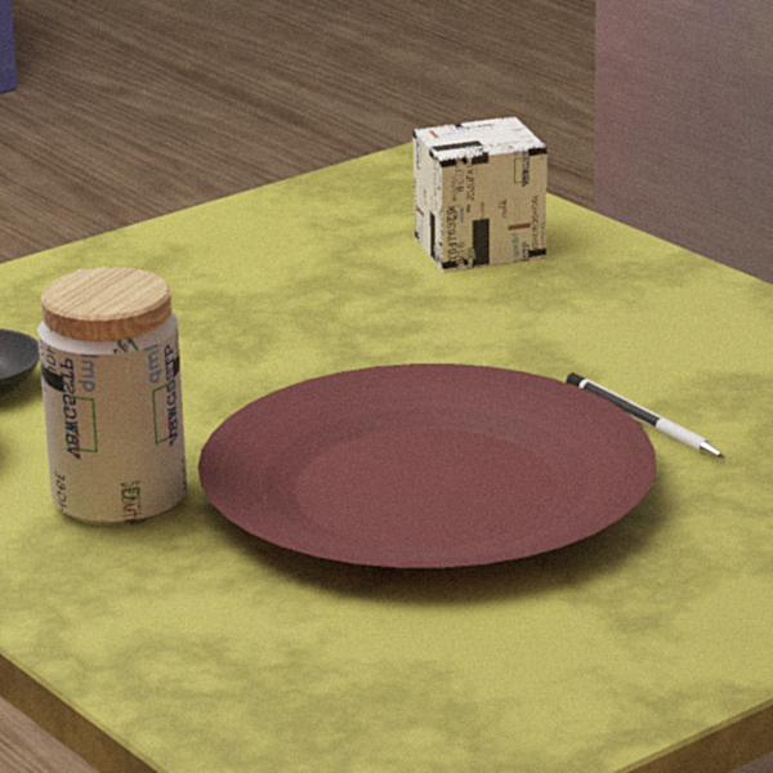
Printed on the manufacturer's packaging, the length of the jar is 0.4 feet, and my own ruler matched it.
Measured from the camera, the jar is 4.4 feet away.
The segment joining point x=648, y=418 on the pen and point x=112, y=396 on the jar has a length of 0.9 feet.
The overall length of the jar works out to 0.4 feet.
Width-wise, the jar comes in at 0.2 feet.
